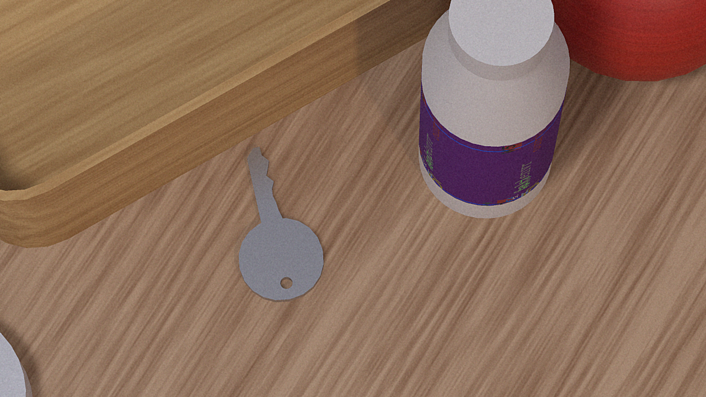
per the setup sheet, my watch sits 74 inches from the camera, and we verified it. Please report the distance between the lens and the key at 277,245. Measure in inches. About 35 inches.
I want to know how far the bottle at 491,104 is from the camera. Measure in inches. About 31.3 inches.
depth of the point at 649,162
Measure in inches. About 35.4 inches.
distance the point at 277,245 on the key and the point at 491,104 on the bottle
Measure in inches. About 4.8 inches.
